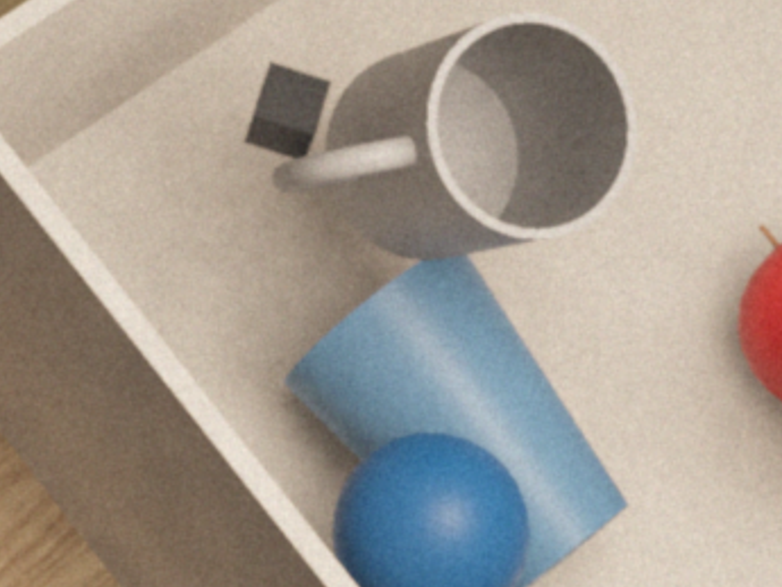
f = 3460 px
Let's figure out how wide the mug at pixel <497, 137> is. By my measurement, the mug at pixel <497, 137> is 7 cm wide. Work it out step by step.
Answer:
True size ≈ 7.0 cm (as stated)
There's nothing to calculate: the width is 7.0 cm.
